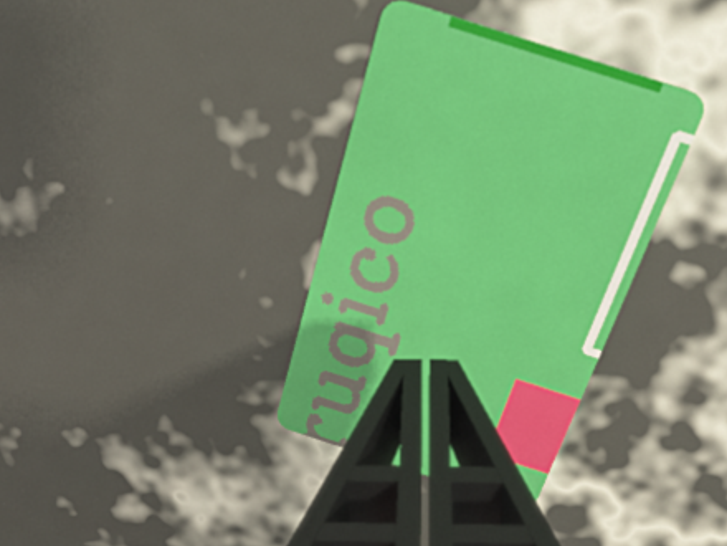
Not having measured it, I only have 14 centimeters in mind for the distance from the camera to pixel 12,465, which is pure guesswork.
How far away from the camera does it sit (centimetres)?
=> Looks like 19.6 centimeters.
